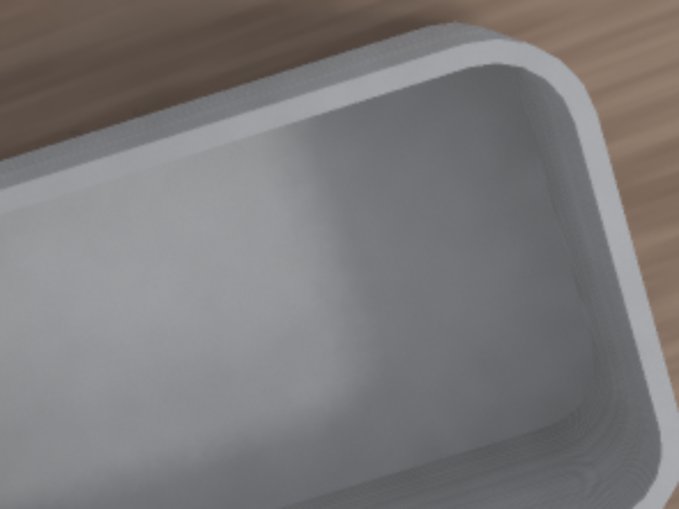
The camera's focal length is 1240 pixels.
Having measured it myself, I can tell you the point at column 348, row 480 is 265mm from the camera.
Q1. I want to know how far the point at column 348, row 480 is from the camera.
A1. 265mm

